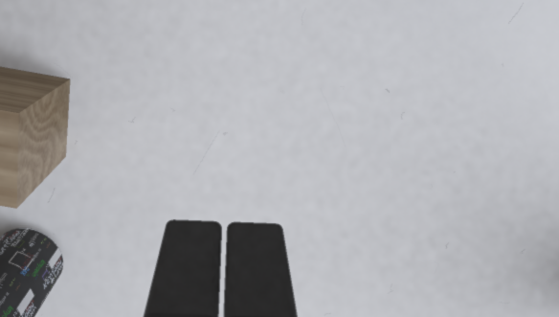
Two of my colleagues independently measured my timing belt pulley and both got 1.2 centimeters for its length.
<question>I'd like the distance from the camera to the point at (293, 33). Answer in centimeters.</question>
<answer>Approximately 33.2 centimeters.</answer>
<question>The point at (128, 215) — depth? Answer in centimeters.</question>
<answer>Approximately 37.5 centimeters.</answer>
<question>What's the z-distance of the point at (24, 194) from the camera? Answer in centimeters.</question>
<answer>Approximately 28.9 centimeters.</answer>
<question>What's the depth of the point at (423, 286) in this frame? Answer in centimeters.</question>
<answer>Approximately 40.6 centimeters.</answer>
